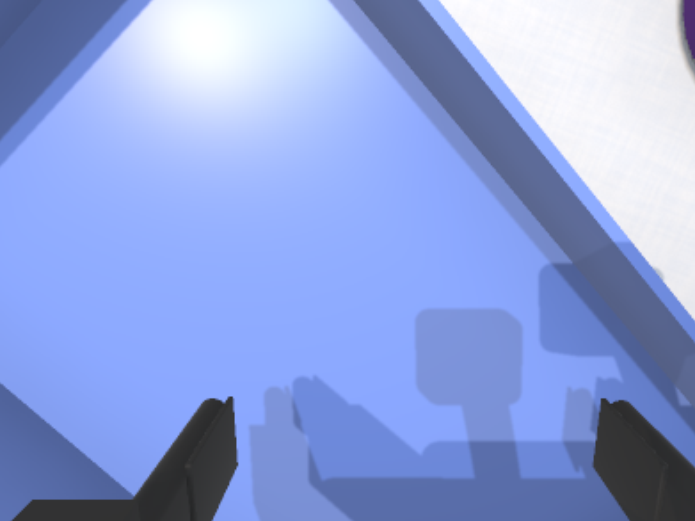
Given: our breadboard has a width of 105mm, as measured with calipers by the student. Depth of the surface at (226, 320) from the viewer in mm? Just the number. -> 175
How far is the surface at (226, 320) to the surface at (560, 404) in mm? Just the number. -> 121
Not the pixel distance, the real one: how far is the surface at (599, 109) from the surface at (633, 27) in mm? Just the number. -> 25
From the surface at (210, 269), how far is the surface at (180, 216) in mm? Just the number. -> 20
